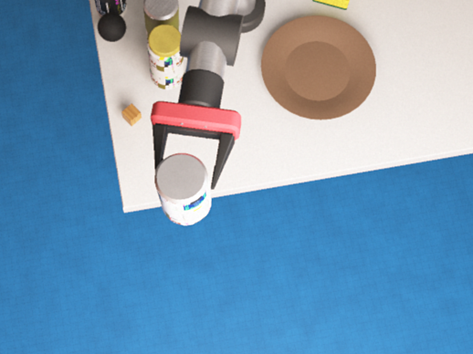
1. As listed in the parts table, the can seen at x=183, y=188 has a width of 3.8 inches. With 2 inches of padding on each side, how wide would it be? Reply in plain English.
That would be 7.8 inches.
